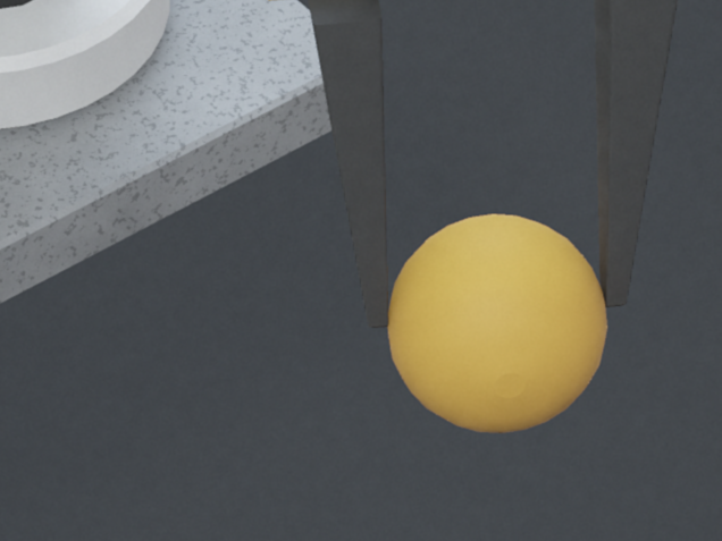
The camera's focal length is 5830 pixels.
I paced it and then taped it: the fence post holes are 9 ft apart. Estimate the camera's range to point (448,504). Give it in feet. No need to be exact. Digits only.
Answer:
10
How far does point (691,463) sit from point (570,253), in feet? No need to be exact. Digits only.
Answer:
4
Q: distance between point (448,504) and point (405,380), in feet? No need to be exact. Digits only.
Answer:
4
